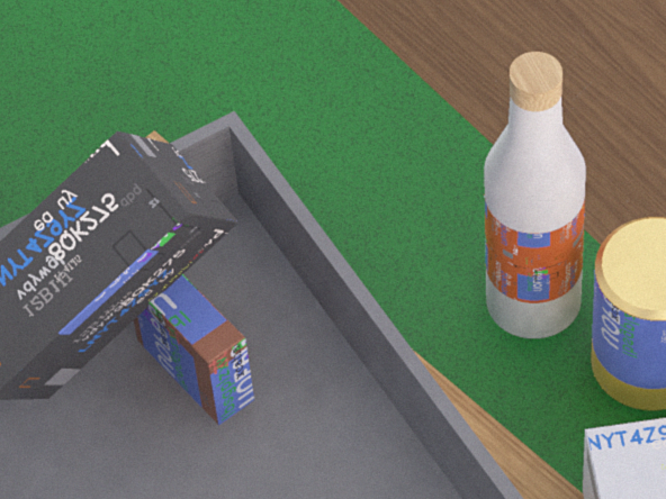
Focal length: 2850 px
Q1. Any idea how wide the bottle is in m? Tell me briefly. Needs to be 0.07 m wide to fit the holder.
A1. roughly 0.06 m

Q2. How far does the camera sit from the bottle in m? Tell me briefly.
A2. About 1.67 m from the camera.

